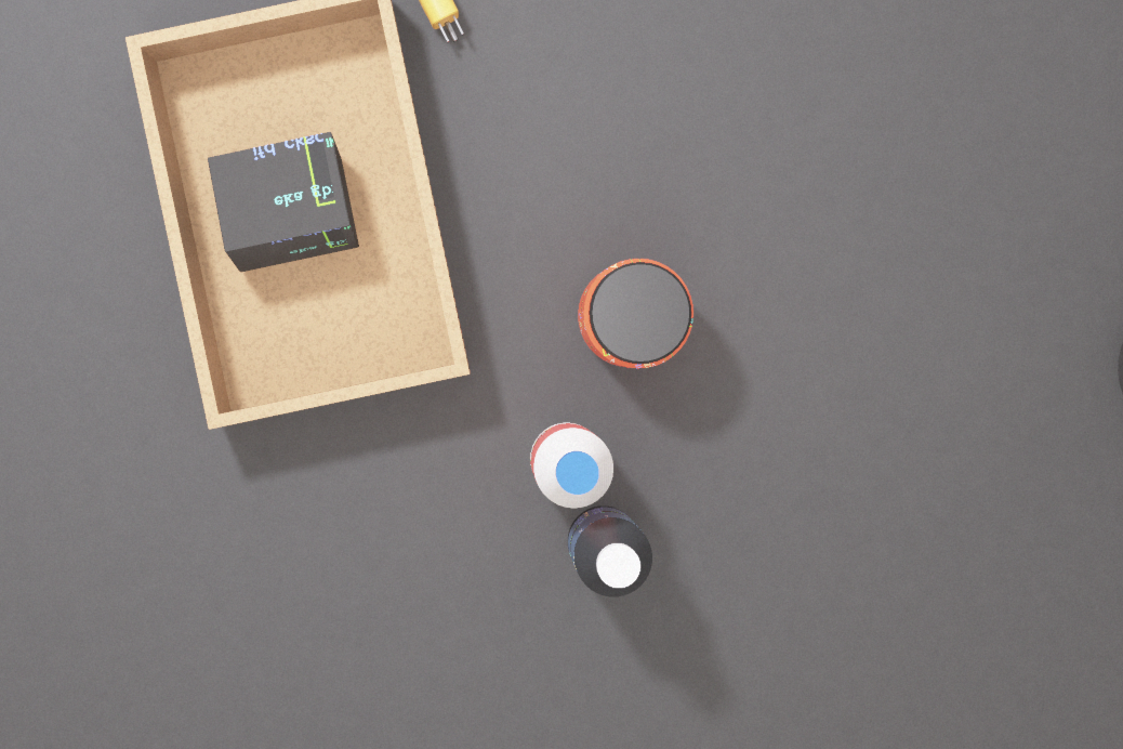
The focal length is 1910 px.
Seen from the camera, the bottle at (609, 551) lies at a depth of 1.33m.
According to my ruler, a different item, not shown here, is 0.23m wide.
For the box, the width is 0.1m.
